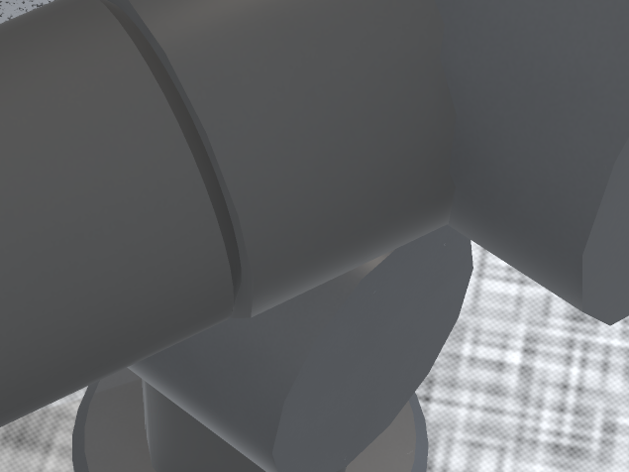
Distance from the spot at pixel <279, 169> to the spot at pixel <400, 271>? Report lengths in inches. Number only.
8
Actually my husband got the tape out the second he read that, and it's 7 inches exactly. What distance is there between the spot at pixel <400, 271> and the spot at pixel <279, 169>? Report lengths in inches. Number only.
7
